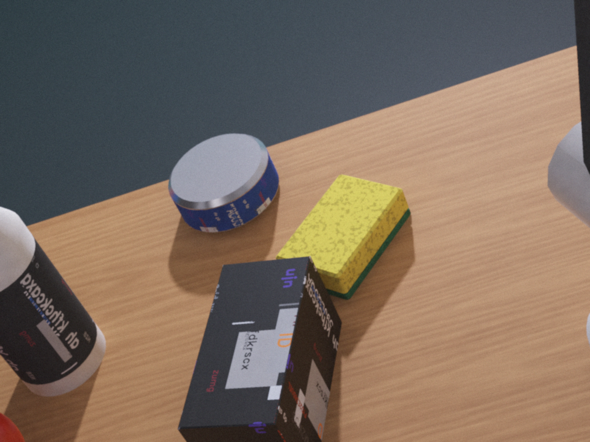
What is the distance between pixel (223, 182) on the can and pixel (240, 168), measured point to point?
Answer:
0.018 metres.
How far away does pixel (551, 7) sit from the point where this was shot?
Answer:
2.156 metres.
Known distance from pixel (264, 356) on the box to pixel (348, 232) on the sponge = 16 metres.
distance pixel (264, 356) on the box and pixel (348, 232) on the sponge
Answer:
About 0.148 metres, going by the photo. Is 16 metres a typo?
